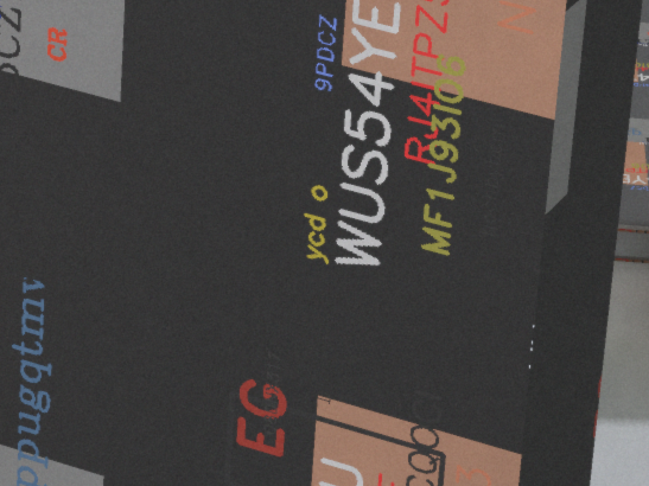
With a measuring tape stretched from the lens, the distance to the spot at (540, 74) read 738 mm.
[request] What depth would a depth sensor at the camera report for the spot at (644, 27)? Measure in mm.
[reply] 1126 mm
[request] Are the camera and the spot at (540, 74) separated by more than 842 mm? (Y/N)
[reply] N
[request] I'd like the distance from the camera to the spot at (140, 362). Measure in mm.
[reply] 806 mm
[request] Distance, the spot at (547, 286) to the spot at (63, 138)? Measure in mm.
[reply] 104 mm
